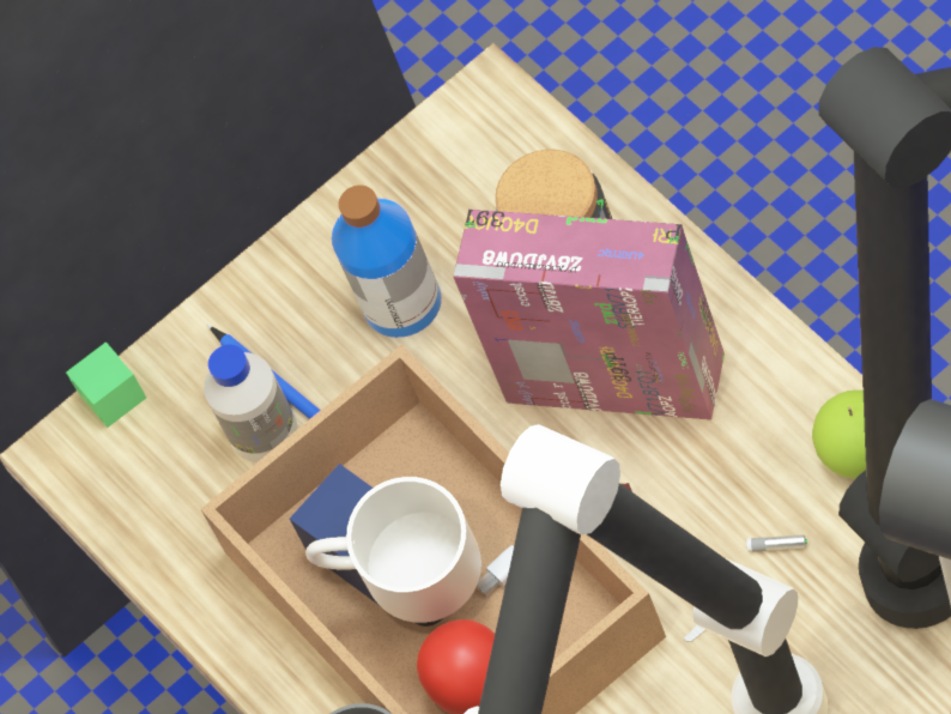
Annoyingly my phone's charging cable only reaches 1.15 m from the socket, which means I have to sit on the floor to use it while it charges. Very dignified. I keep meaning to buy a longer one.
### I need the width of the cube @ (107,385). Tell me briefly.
Roughly 0.04 m.

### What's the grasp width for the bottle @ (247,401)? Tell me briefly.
Around 0.05 m across.

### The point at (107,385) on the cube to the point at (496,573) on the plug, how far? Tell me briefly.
Around 0.36 m, point to point.

